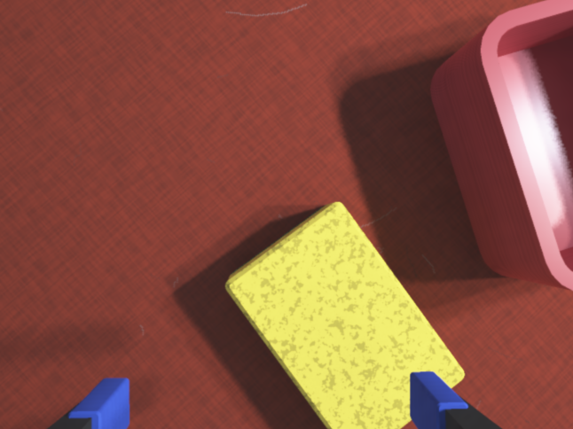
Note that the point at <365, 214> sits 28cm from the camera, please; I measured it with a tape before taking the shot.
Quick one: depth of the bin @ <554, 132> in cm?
Around 28.6cm
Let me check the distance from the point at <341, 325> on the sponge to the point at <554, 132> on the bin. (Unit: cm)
Around 19cm
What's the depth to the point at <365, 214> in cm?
28cm
